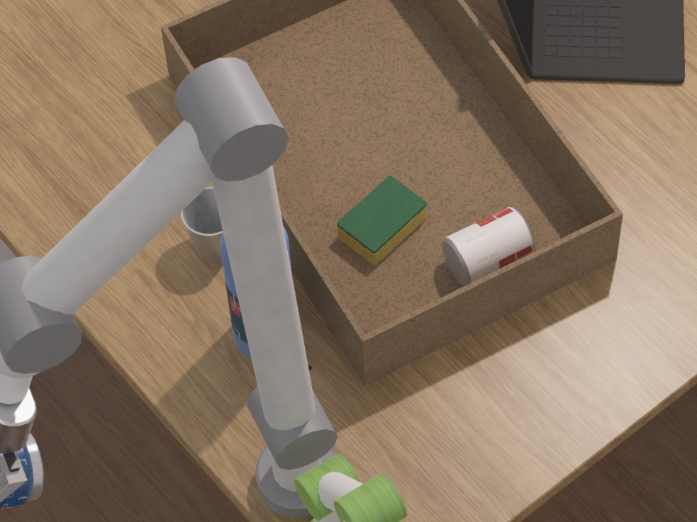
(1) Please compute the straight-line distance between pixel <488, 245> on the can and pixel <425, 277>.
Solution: approximately 0.11 m
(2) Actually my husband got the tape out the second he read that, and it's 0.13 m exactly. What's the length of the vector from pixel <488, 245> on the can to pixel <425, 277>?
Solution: 0.13 m
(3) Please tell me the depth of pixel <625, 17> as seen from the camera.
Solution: approximately 3.82 m
